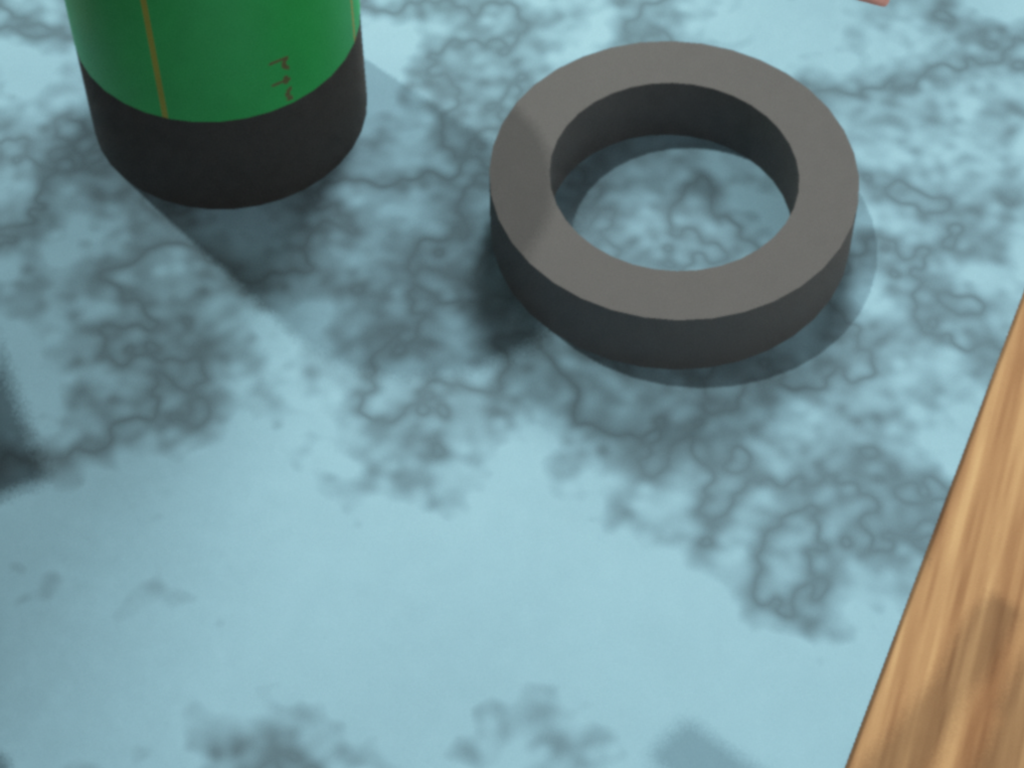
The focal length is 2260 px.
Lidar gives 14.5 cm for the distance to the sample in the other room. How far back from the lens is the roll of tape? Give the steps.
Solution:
Actual span ≈ 11.1 cm
Endpoints: (490, 205), (857, 205)
Span in pixels = 857 - 490 = 367 px
Depth = focal length · actual span / span in pixels = 2260 · 11.1 / 367 = 68.4 cm
